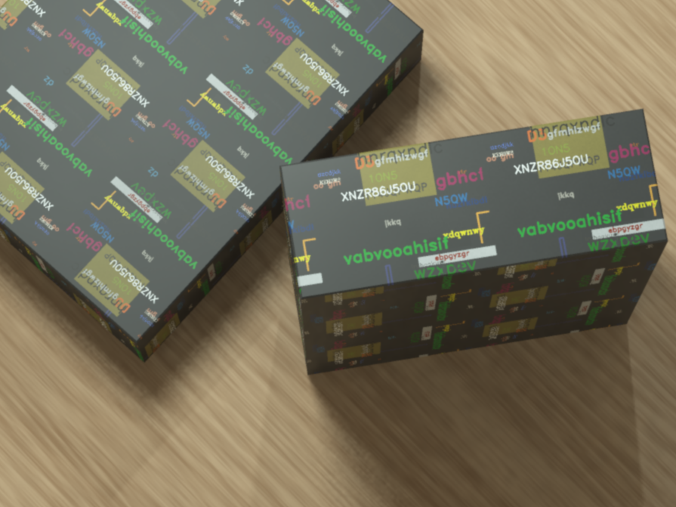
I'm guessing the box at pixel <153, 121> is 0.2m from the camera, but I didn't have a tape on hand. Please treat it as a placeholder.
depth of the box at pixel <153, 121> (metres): 1.42
